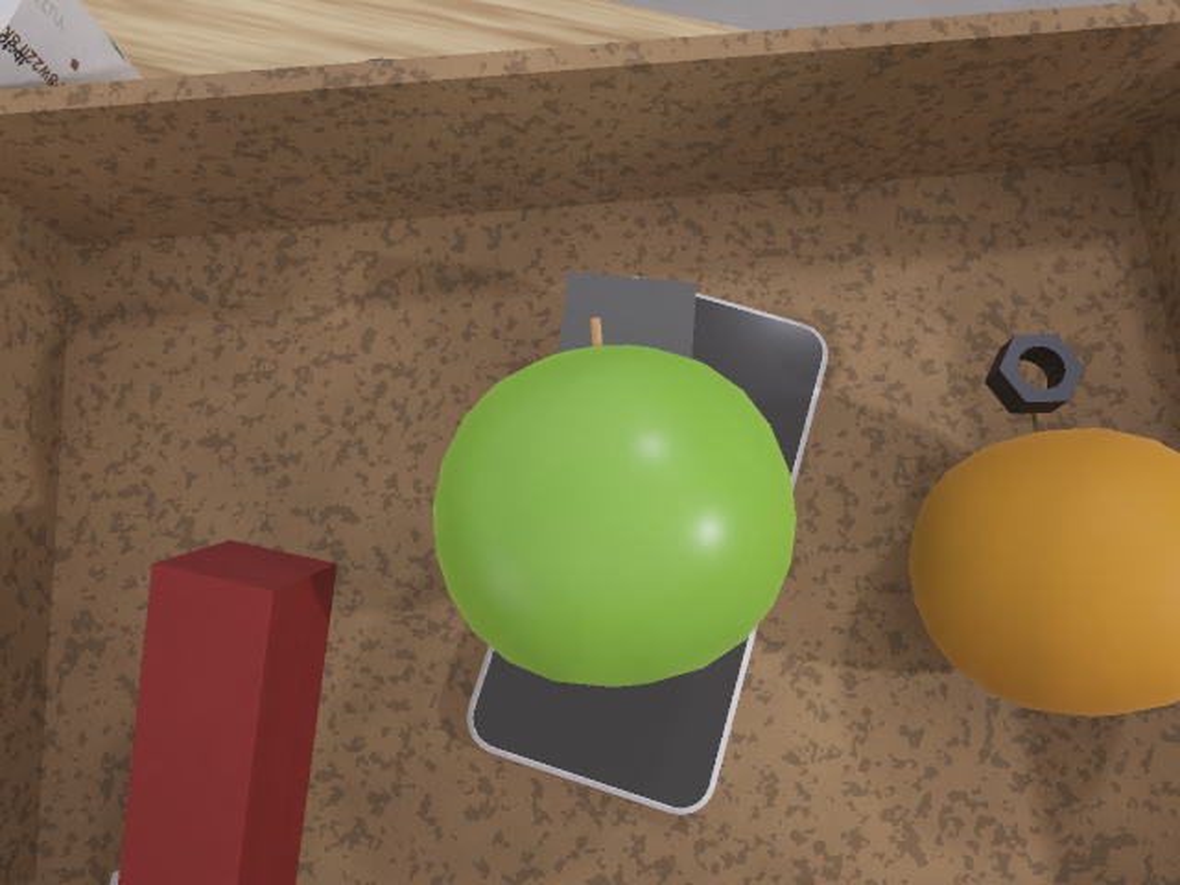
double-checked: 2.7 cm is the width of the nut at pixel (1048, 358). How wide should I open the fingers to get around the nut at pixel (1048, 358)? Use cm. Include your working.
True size ≈ 2.7 cm (your figure)
So the width is 2.7 cm.
